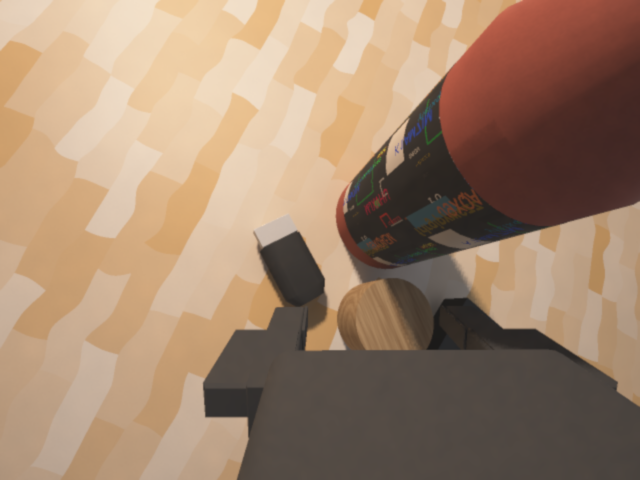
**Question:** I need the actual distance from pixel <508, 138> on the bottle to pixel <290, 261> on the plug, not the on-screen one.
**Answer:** 0.111 m.

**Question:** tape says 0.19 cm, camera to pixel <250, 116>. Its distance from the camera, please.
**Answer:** About 0.19 m, going by the photo. Is 0.19 cm a typo?

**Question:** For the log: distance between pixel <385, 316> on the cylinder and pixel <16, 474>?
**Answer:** 0.17 m.

